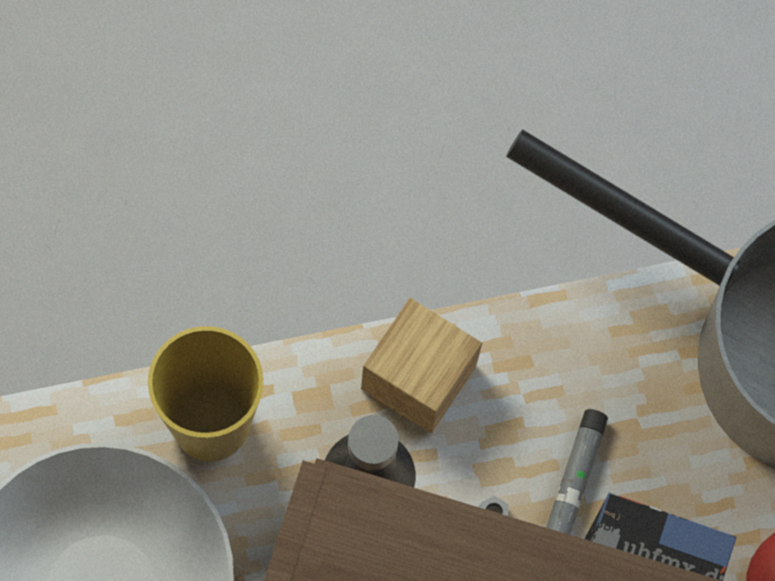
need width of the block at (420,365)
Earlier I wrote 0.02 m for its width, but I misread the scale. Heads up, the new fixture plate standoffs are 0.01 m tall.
0.06 m

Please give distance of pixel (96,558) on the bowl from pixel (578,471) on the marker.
0.34 m

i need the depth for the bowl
1.69 m

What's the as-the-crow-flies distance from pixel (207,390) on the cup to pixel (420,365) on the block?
0.16 m

